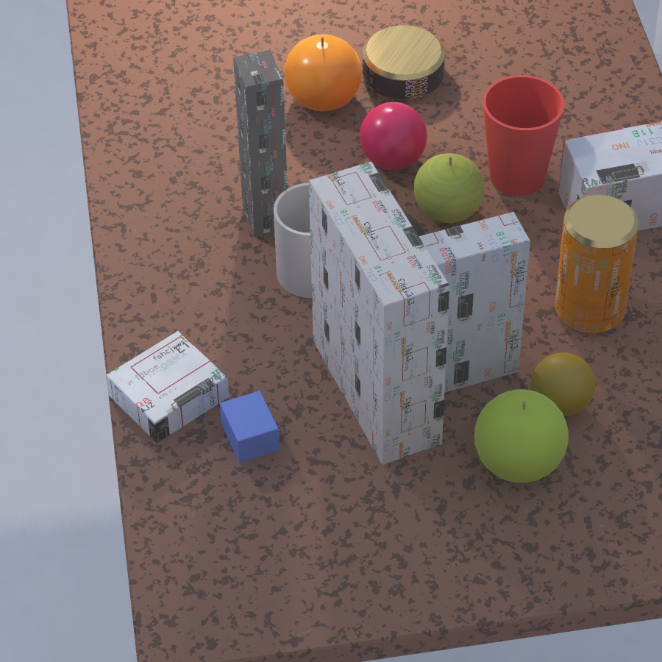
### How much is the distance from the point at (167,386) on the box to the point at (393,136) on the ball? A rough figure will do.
0.4 m.

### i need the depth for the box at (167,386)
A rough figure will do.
1.8 m.

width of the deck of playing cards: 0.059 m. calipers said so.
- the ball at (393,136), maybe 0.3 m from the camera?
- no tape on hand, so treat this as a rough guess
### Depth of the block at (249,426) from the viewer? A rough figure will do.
1.7 m.

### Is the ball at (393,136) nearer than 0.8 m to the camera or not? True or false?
False.

